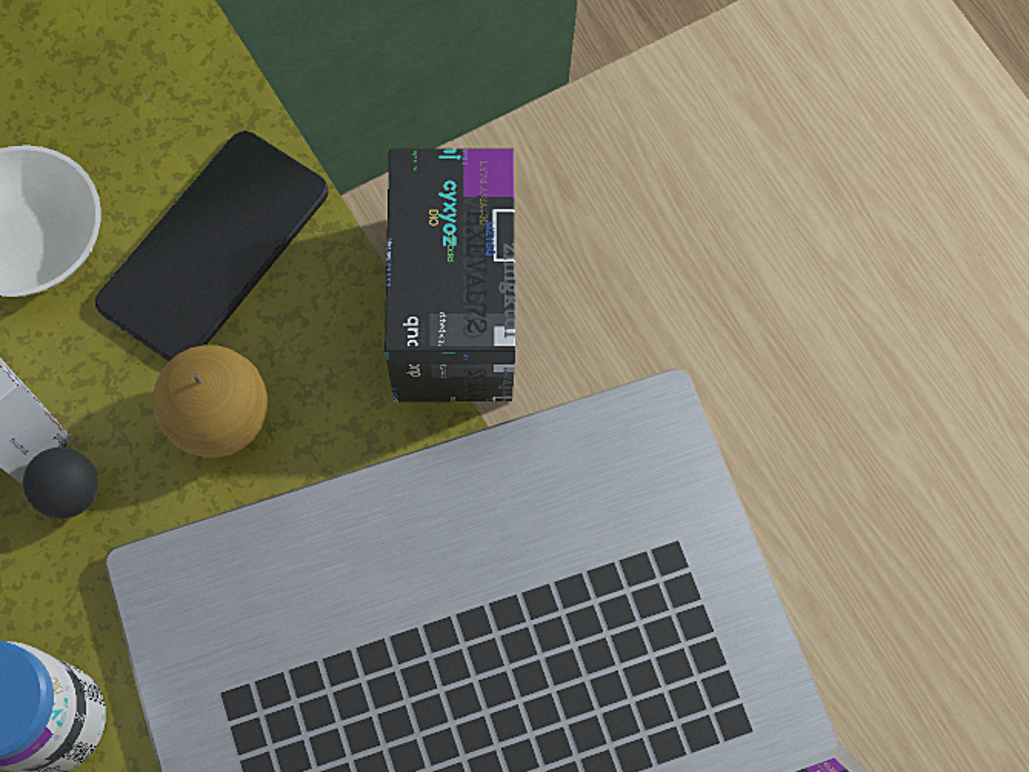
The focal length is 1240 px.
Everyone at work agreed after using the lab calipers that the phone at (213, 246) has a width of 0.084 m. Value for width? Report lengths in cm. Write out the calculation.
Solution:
Real span = 8.4 cm (your figure)
So the width is 8.4 cm.
